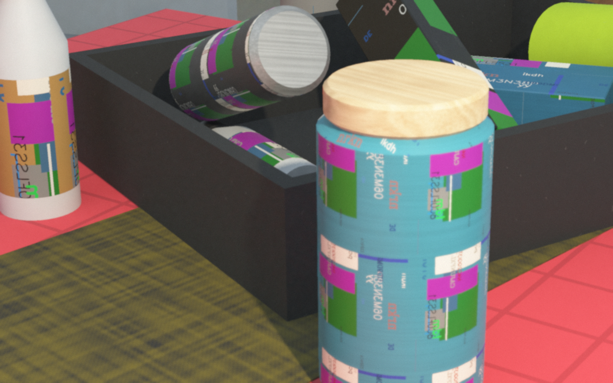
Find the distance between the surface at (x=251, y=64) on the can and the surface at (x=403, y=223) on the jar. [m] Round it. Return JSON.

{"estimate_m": 0.23}

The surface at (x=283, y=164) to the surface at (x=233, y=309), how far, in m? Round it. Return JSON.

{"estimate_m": 0.11}

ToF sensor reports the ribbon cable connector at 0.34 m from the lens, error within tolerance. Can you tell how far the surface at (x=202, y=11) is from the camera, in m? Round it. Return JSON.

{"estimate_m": 4.38}

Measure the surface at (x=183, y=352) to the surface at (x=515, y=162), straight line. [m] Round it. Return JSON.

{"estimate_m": 0.22}

